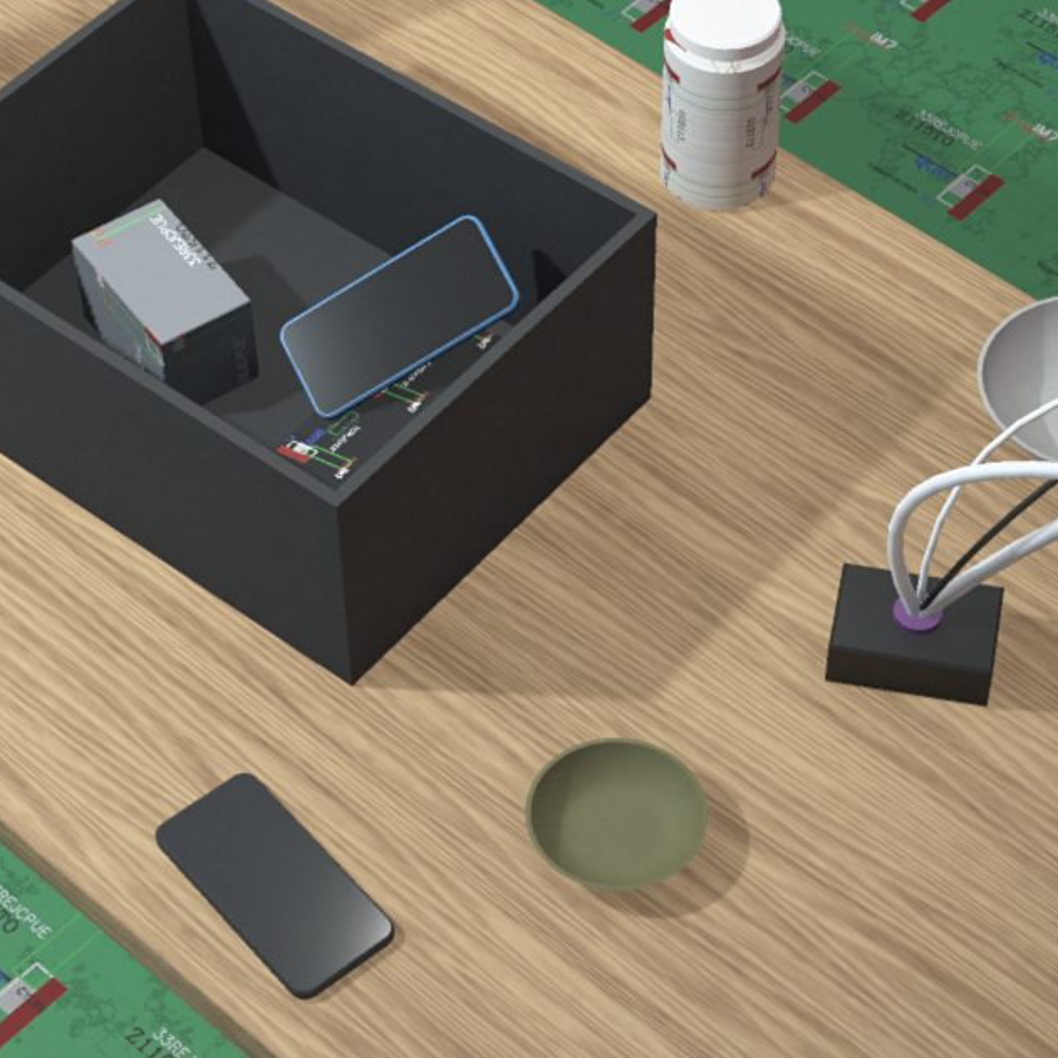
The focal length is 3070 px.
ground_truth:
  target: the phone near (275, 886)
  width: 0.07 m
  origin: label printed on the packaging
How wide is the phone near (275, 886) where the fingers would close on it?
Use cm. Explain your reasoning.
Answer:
Real size = 7.0 cm, as given
So the width is 7.0 cm.
